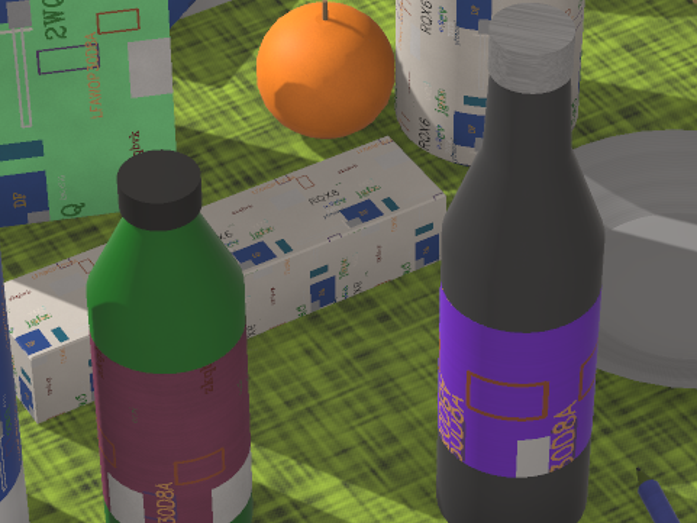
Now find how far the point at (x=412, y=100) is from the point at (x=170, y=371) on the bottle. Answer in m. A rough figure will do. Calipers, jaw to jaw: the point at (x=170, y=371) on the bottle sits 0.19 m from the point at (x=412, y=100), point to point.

0.19

